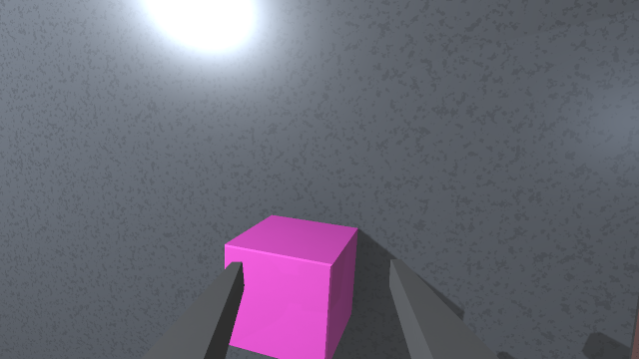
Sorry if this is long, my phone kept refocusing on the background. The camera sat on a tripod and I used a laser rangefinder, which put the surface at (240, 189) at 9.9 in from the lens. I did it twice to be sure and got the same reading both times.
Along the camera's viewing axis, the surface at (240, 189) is 9.9 in out.
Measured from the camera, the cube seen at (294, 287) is 7.2 in away.
